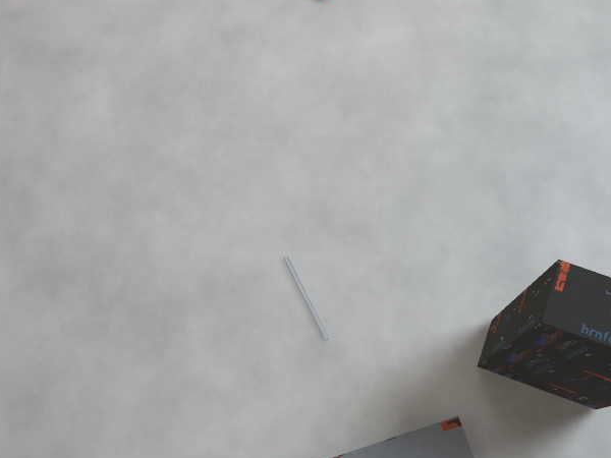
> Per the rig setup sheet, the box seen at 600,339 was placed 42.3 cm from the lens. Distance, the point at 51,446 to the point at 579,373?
37.7 cm
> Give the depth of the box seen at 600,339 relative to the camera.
42.3 cm
